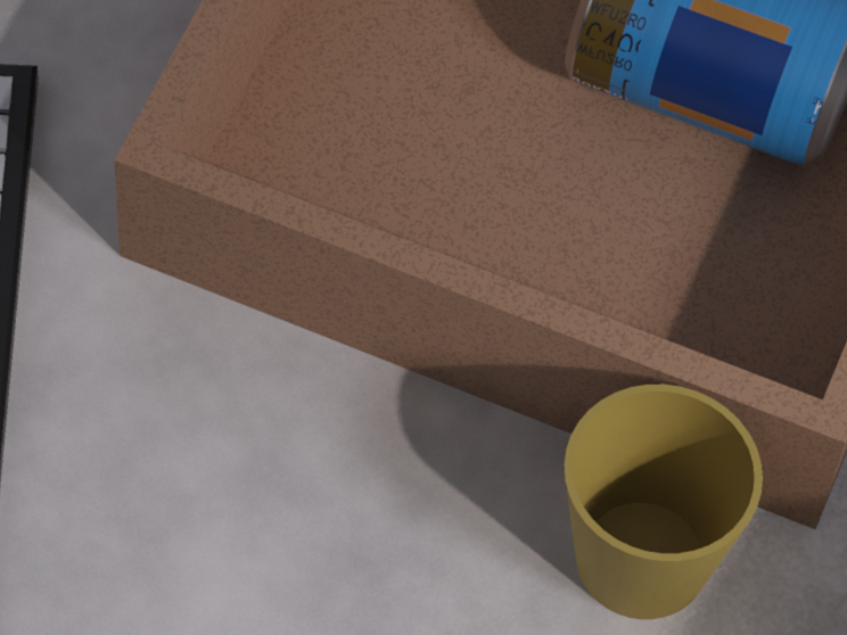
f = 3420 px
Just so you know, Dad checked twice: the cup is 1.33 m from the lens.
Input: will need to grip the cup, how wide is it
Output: 0.07 m
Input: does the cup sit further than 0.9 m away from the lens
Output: yes
